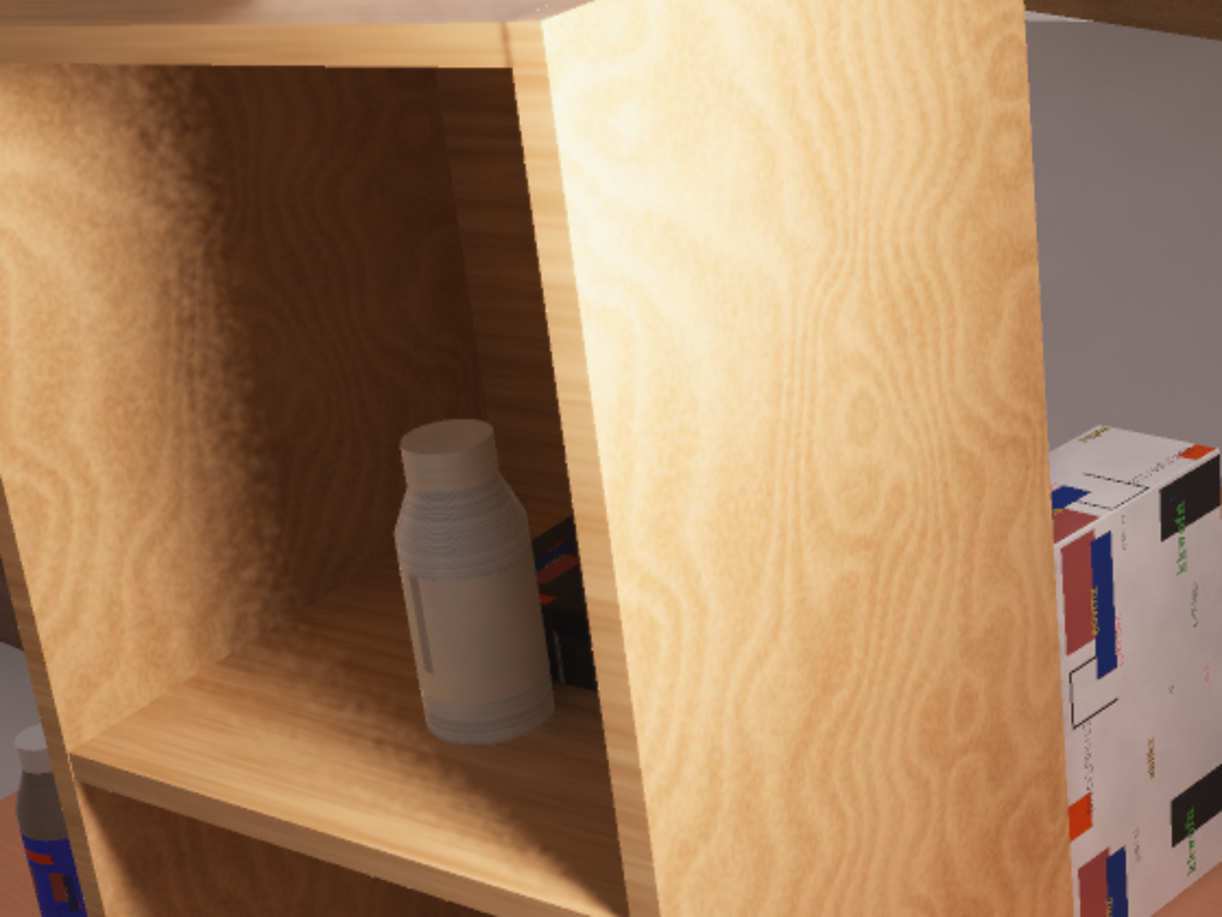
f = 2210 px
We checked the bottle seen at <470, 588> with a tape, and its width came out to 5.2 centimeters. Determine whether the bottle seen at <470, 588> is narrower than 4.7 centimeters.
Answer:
nope
